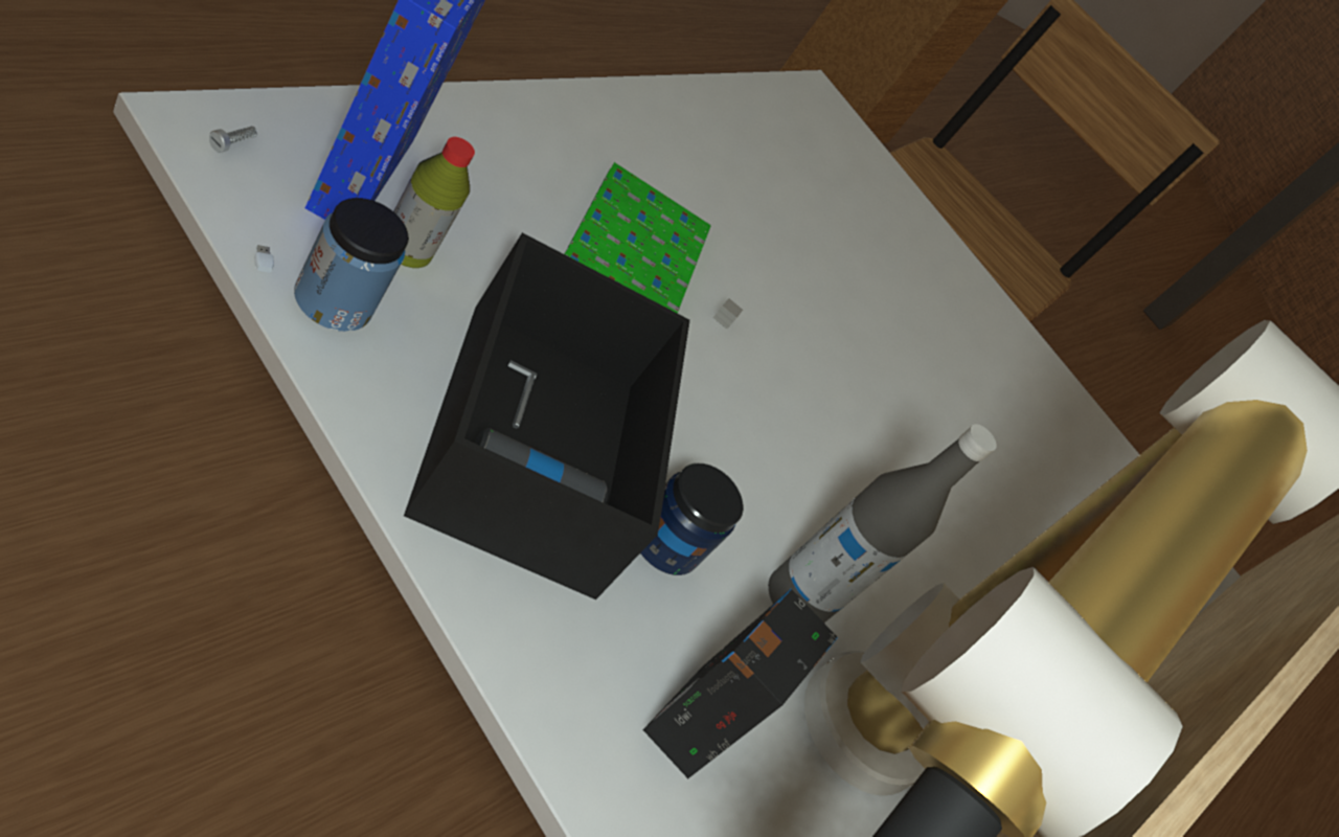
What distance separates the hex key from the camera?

around 130 centimeters

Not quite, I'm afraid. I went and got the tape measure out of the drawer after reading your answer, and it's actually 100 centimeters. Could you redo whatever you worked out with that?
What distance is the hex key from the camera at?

100 centimeters

